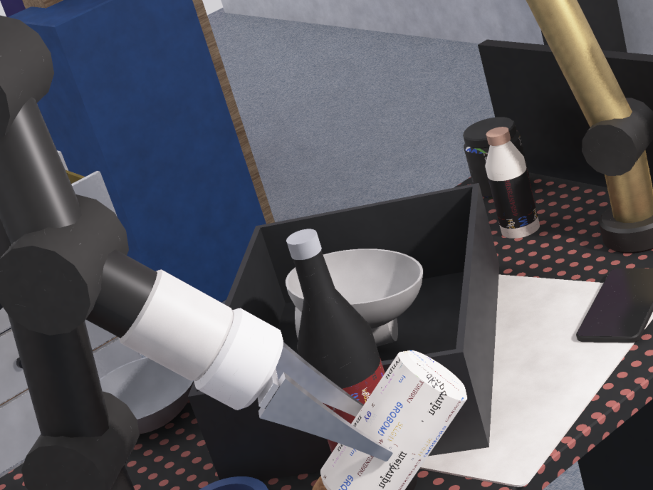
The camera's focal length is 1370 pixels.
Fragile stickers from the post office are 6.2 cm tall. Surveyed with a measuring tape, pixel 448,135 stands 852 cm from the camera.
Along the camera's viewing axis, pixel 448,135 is 852 cm out.
